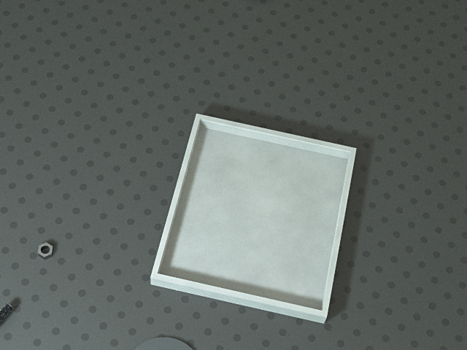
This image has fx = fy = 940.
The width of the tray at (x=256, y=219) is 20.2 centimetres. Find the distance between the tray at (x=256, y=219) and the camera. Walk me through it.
True size ≈ 20.2 cm (as stated)
Opposite edges: (172, 198), (341, 236)
Size in the image = sqrt((341 - 172)^2 + (236 - 198)^2) = 173 px
Distance = focal length * true size / size in the image = 940 * 20.2 / 173 = 109.8 cm
